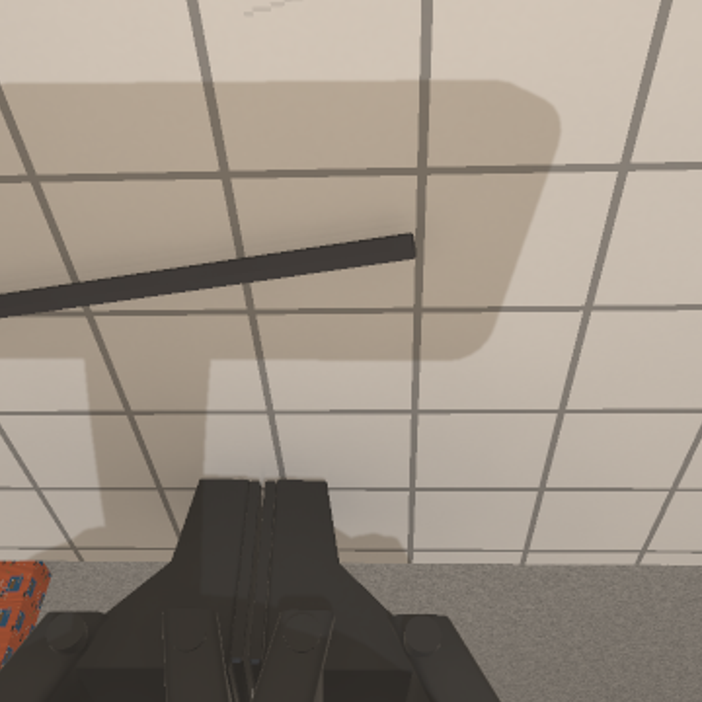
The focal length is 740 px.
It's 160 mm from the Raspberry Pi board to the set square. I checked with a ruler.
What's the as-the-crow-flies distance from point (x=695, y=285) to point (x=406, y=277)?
Taking depth into account, point (x=695, y=285) and point (x=406, y=277) are 33 mm apart.
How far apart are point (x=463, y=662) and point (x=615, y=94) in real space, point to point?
The direct distance between point (x=463, y=662) and point (x=615, y=94) works out to 69 mm.
